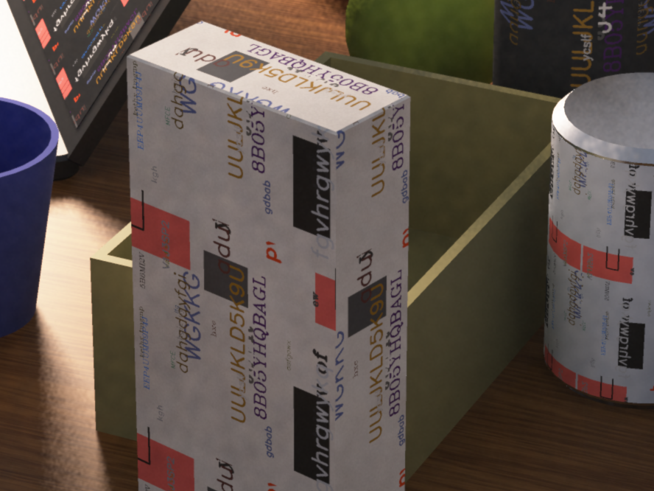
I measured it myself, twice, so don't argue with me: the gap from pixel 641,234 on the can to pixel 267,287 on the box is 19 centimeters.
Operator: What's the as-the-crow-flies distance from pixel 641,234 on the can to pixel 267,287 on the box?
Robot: 19 centimeters.
